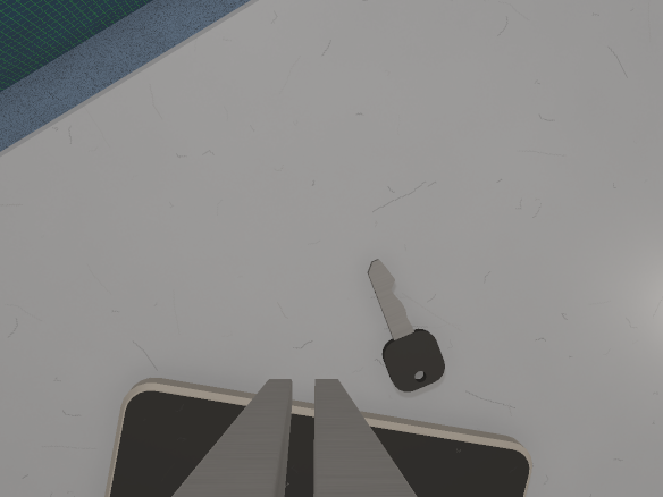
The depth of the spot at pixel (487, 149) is 7 inches.
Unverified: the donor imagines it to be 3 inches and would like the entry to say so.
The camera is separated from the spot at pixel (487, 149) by 7 inches.
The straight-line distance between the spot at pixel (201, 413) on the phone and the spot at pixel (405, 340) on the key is 3 inches.
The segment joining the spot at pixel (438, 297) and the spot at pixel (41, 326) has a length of 5 inches.
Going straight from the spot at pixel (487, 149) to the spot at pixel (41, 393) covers 7 inches.
